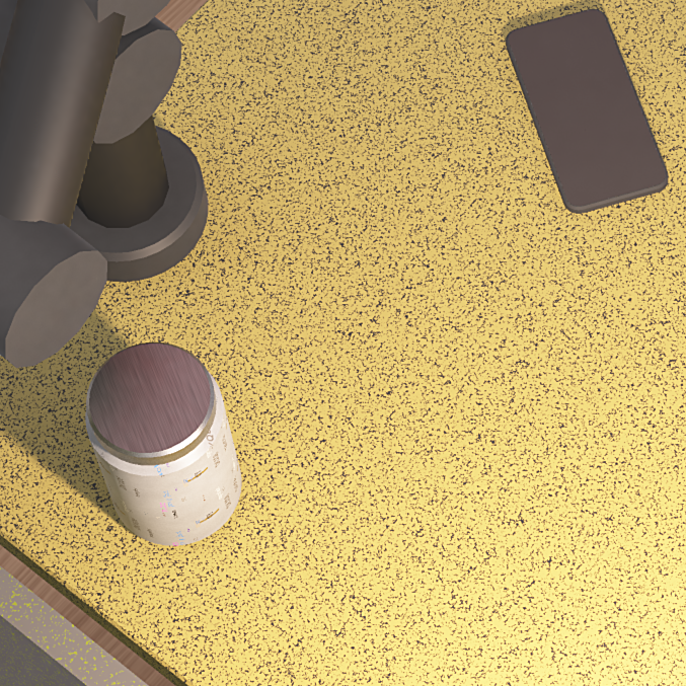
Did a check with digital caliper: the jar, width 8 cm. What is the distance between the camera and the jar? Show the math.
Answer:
True span ≈ 8.0 cm (from the question)
Edge pixels: (98, 462), (228, 425)
Span in the image = √((228 − 98)² + (462 − 425)²) = 135 px
Focal length ≈ 2660 px
Distance = focal length × true span ÷ span in the image = 2660 × 8.0 ÷ 135 = 157.6 cm
